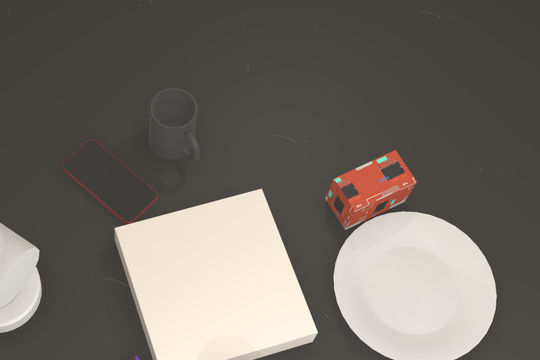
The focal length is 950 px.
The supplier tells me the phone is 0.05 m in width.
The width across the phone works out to 0.05 m.
